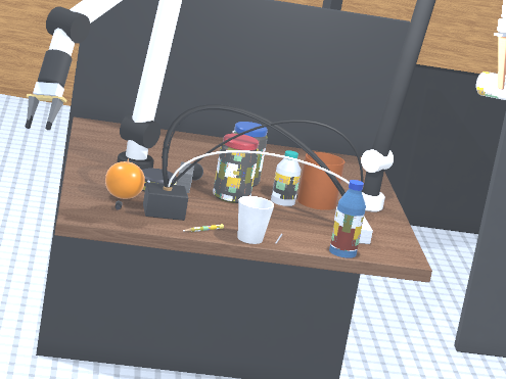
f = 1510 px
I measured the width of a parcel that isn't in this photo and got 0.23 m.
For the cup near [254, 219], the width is 0.06 m.
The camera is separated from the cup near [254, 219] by 3.1 m.
